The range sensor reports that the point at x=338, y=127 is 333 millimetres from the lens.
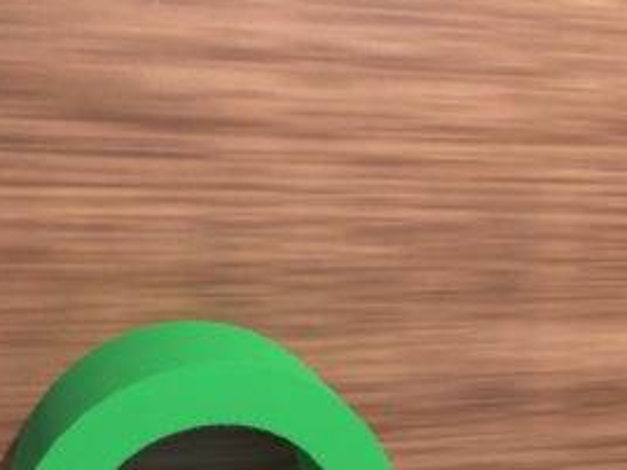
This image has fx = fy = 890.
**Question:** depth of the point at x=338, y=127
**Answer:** 333 millimetres

